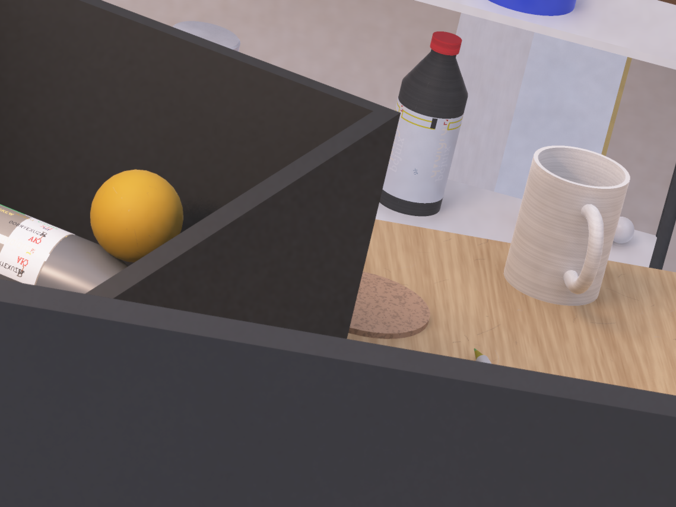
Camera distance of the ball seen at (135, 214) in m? 1.9 meters
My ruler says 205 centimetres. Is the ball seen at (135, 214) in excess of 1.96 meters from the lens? yes
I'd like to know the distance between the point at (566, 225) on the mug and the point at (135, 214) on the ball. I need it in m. 0.38 meters
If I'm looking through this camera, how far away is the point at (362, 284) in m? 2.27 meters
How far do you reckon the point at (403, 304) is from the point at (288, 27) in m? 3.28 meters
